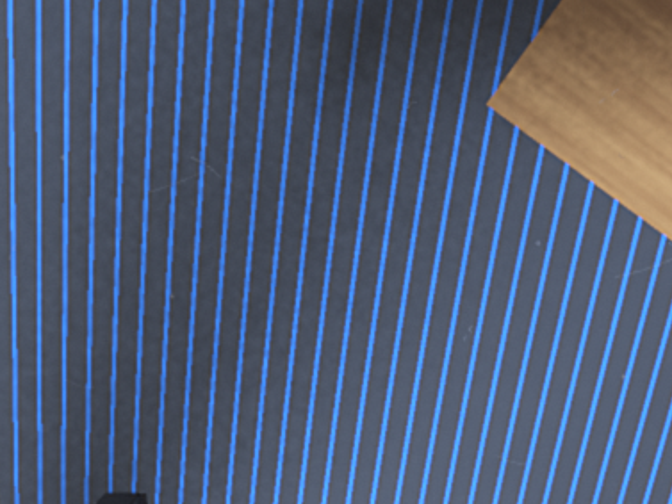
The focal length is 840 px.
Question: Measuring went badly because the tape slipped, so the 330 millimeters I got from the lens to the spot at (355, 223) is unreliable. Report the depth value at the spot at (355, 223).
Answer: Roughly 284 millimeters

